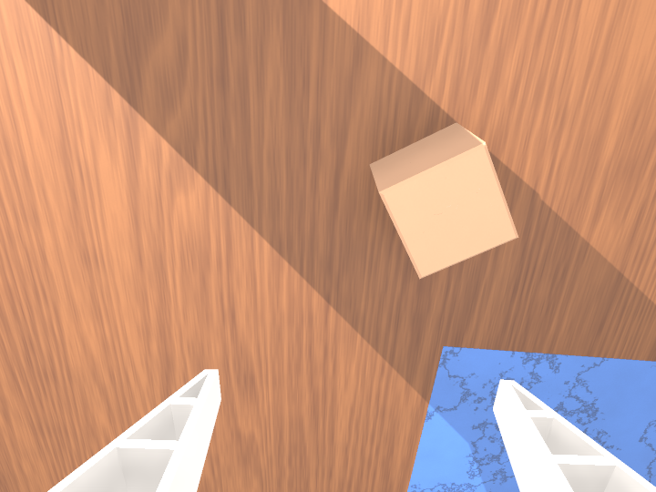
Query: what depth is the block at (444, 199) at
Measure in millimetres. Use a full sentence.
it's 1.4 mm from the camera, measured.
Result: Roughly 206 mm. The 1.4 mm figure must have the wrong number or unit.
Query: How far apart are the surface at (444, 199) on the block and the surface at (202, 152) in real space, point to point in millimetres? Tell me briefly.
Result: ~132 mm
